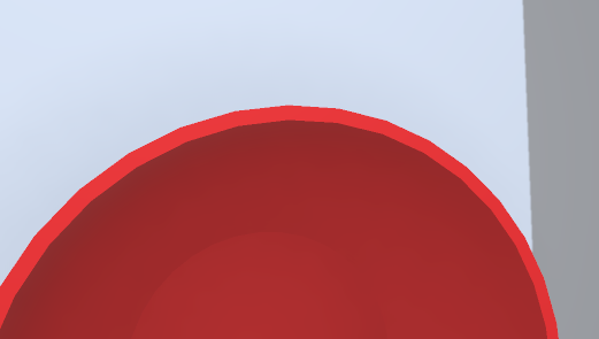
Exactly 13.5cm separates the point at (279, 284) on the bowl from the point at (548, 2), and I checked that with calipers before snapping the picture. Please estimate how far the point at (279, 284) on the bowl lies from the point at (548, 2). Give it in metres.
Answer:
0.135 metres
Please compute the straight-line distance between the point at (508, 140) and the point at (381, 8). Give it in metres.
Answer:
0.063 metres
